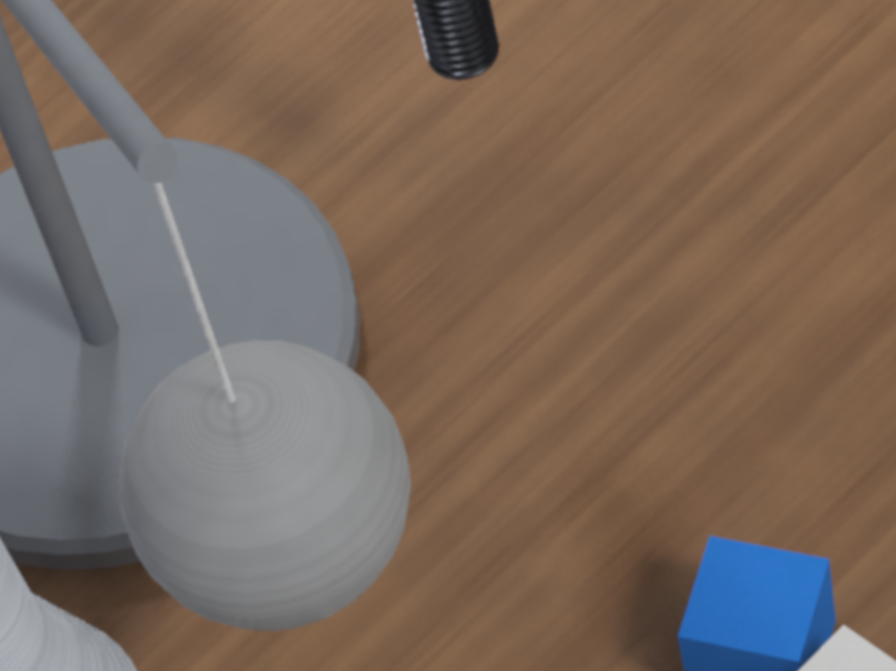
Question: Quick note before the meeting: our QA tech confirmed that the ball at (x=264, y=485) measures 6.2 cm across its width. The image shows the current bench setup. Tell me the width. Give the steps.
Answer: Actual size: about 6.2 cm (your figure)
No estimate is needed, so the answer is 6.2 cm.
